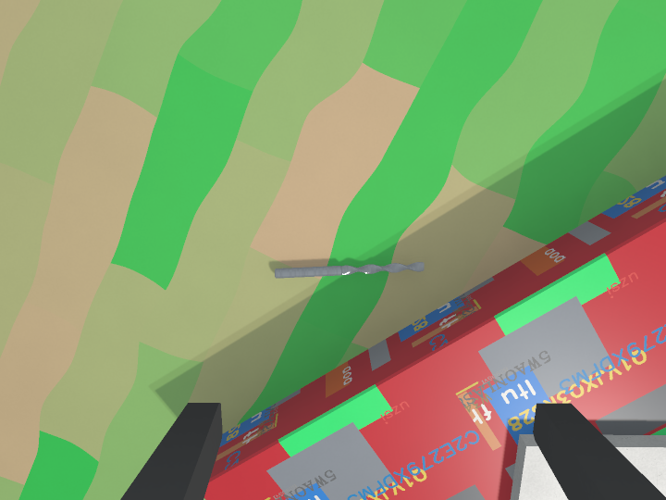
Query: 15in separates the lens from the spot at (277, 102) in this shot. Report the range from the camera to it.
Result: 15in
